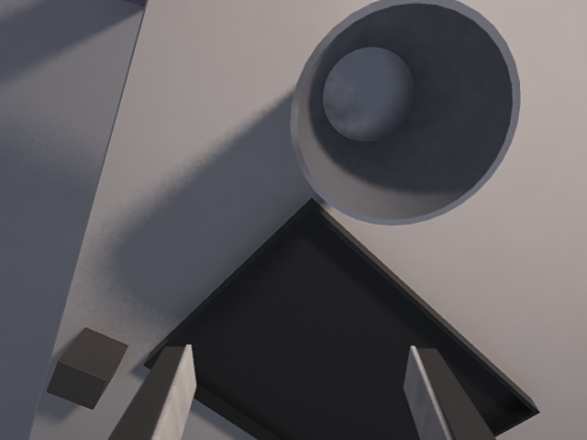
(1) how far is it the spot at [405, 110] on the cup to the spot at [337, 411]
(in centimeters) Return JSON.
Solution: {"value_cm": 28}
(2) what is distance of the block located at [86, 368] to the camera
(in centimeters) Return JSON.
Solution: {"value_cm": 30.4}
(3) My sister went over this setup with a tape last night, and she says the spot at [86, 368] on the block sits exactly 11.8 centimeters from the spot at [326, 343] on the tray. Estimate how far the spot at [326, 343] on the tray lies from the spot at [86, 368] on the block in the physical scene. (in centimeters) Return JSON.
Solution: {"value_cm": 11.8}
